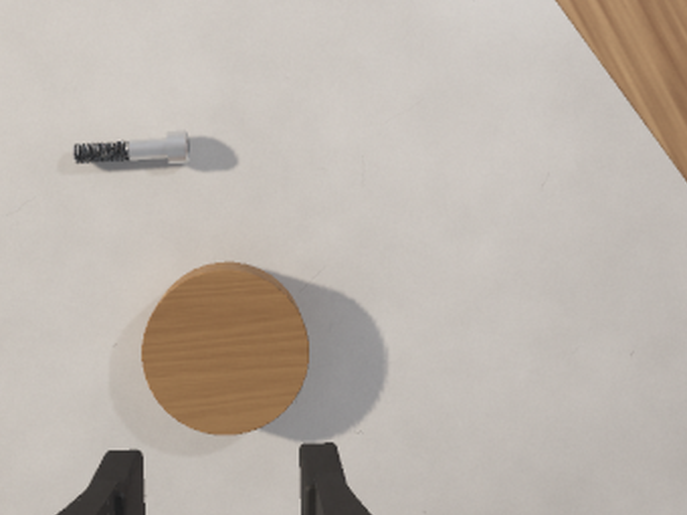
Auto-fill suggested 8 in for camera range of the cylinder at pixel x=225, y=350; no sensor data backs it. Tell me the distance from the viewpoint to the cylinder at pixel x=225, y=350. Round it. The cylinder at pixel x=225, y=350 sits about 10 in away.
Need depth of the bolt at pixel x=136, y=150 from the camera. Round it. Depth: 9 in.
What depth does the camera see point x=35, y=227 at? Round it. The camera is 10 in from point x=35, y=227.
